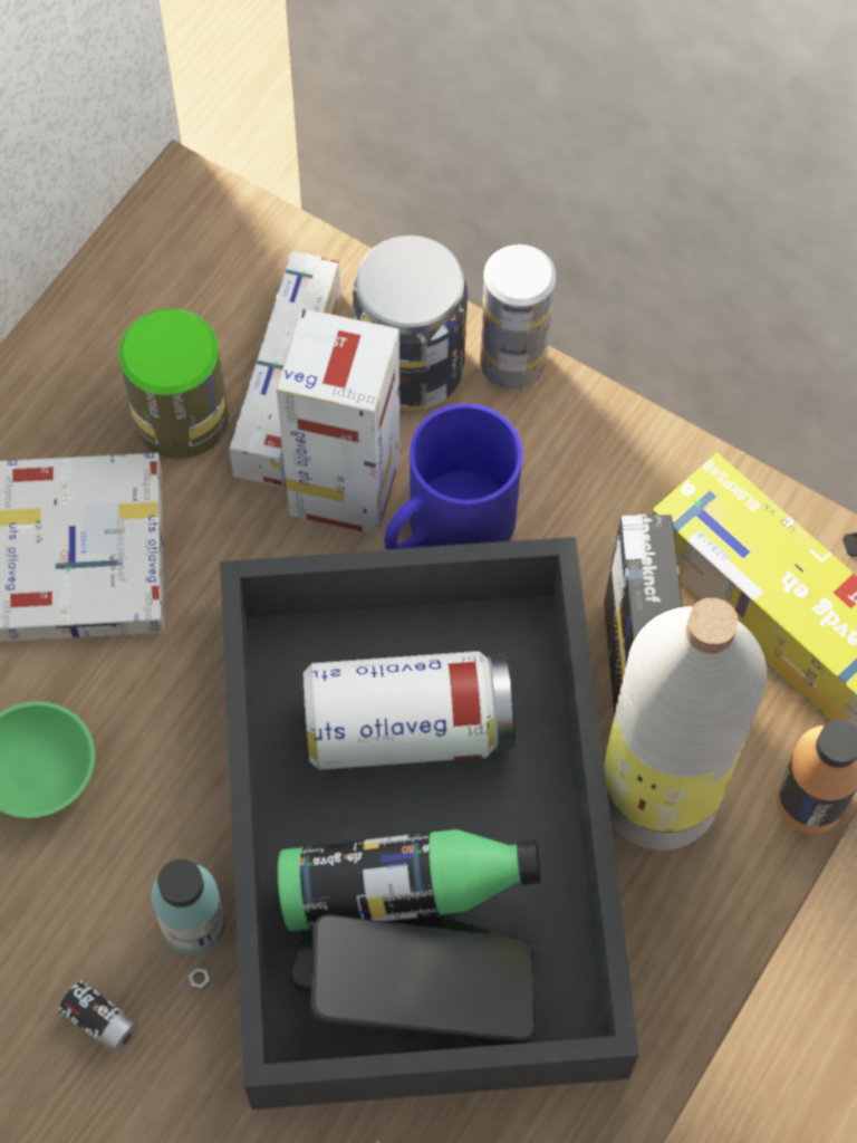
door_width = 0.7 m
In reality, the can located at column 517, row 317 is 0.05 m wide.
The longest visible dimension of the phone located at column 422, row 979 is 0.16 m.
